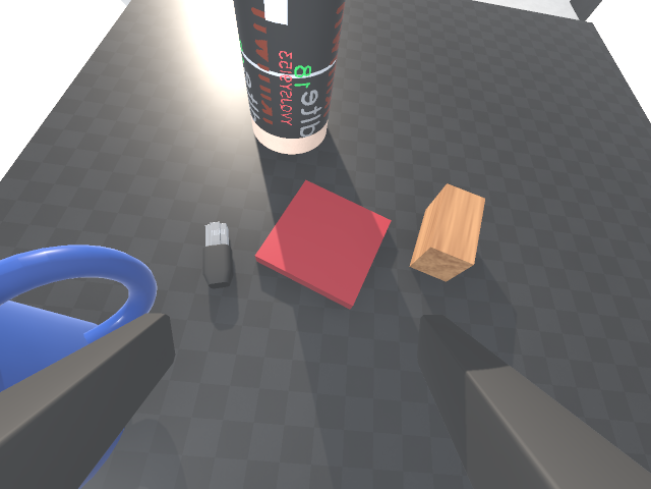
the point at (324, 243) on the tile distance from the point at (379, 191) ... 63 millimetres
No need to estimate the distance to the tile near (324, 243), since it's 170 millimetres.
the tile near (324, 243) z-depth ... 170 millimetres
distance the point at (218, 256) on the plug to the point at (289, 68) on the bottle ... 108 millimetres
